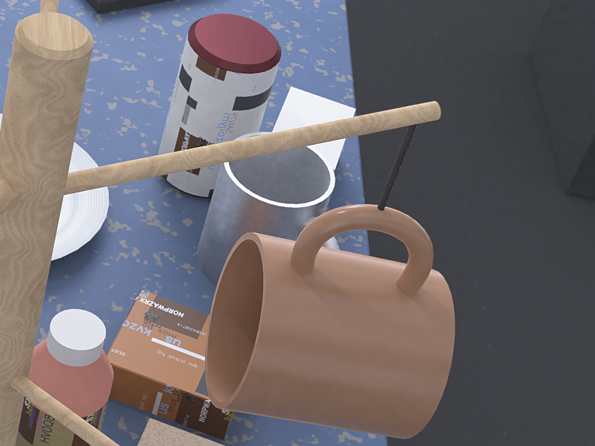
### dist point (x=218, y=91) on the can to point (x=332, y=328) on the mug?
That's roughly 43.6 cm.

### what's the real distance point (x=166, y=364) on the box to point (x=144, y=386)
Straight line: 1.9 cm.

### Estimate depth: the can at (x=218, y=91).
The camera is 98.5 cm from the can at (x=218, y=91).

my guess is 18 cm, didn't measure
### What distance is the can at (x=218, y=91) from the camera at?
Somewhere near 98.5 cm.

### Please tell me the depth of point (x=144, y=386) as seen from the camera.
87.6 cm, roughly.

